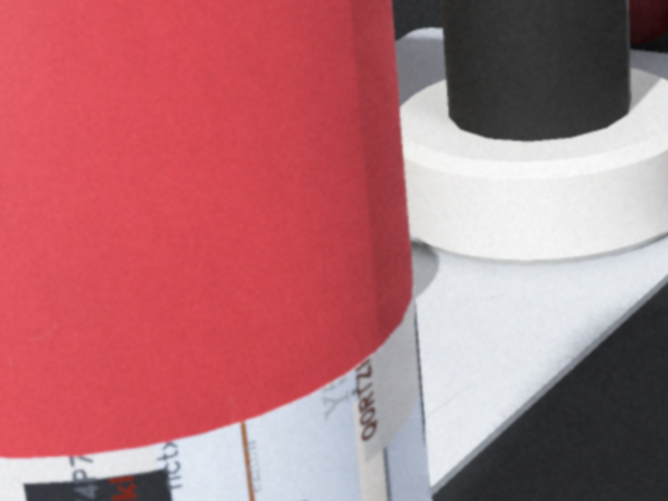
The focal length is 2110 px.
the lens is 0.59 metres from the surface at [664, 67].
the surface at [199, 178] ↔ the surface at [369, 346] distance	0.03 metres
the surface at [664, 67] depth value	0.59 metres
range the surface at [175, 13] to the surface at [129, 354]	0.03 metres
